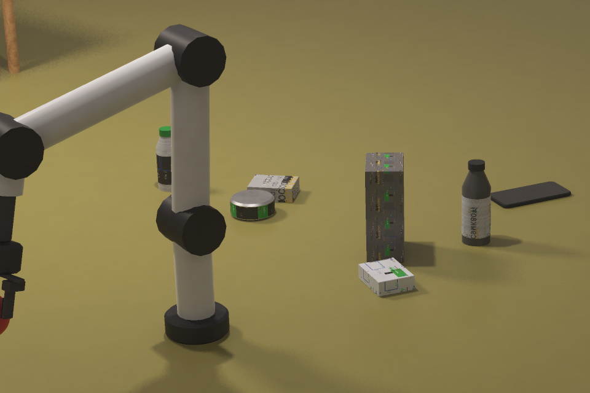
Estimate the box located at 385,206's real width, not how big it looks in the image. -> 0.07 meters
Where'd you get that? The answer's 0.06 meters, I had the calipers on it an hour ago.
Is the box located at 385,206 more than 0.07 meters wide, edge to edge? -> no
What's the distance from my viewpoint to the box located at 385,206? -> 2.57 meters
